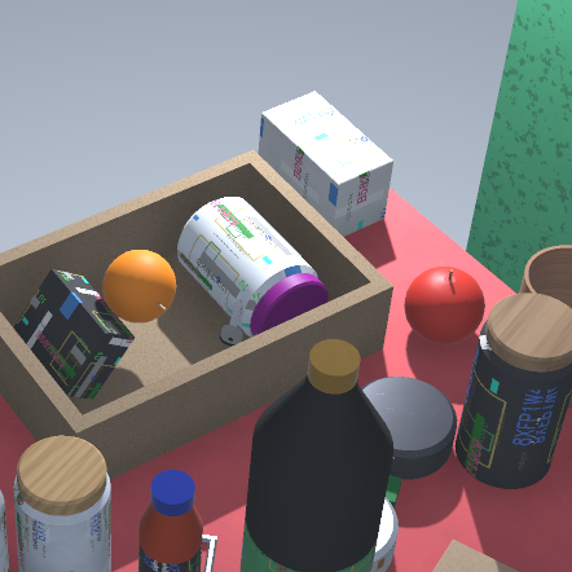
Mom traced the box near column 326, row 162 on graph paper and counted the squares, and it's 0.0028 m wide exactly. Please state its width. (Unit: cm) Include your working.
0.0028 m can't be right, so I'll go by the picture.
Distance ~ 153.2 cm
Opposite edges: (298, 191), (357, 129)
Apparent size = sqrt((357 - 298)**2 + (191 - 129)**2) = 86 px
Focal length ~ 1710 px
True size = distance * apparent size / focal length = 153.2 * 86 / 1710 = 7.7 cm
